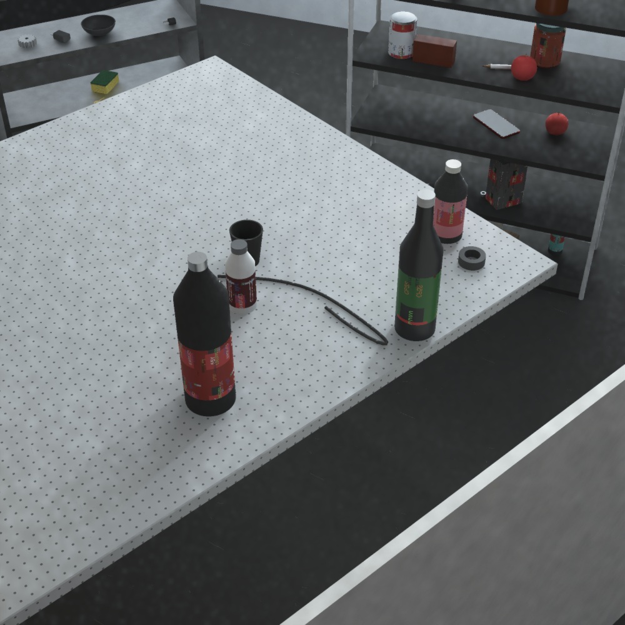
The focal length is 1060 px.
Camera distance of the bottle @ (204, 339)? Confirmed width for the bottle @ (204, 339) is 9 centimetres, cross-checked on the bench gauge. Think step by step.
True size = 9.0 cm (given)
Opposite edges: (178, 336), (231, 331)
Size in the image = sqrt((231 - 178)**2 + (336 - 331)**2) = 53 px
Depth = focal length * true size / size in the image = 1060 * 9.0 / 53 = 180.0 cm
